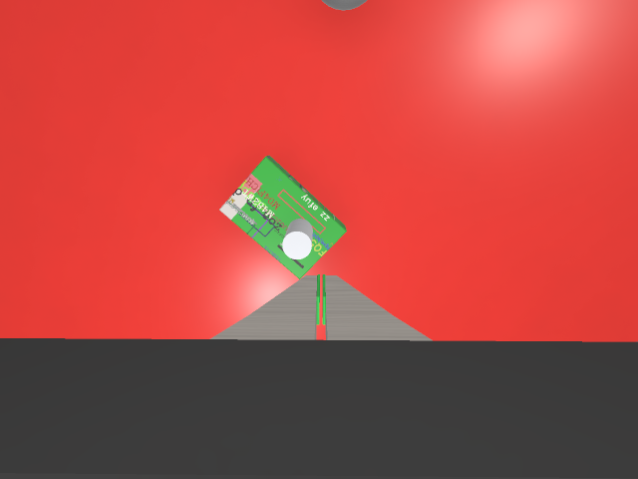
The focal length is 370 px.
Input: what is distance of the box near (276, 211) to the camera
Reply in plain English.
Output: 33 centimetres, roughly.
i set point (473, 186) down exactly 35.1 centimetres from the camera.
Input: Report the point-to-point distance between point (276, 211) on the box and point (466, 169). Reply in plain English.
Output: 18.3 centimetres
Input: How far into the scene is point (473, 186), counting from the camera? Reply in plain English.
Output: That's 35.1 centimetres.
